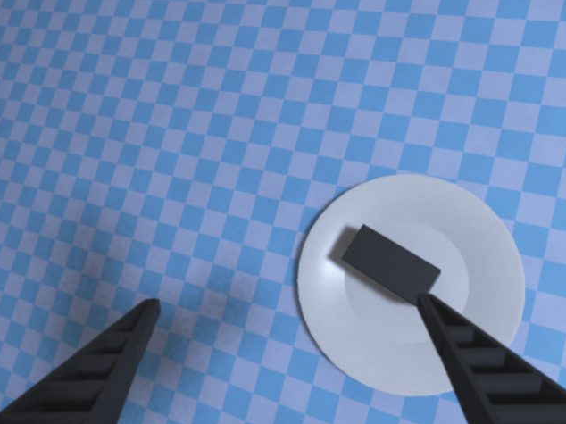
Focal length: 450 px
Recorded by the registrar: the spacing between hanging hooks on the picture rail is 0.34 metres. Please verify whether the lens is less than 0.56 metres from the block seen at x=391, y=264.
Yes.
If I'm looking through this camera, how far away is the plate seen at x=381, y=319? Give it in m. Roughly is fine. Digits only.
0.42
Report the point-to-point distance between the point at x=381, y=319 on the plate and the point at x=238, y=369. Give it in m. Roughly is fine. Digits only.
0.16
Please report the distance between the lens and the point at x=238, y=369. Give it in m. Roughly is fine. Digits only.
0.46
